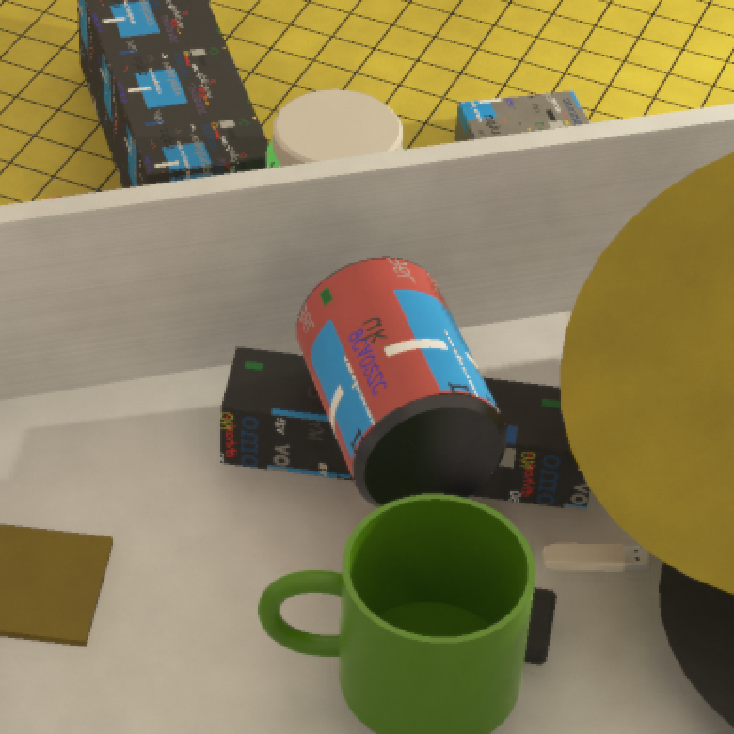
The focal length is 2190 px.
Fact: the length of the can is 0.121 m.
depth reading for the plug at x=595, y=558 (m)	1.064
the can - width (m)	0.07
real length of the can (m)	0.121
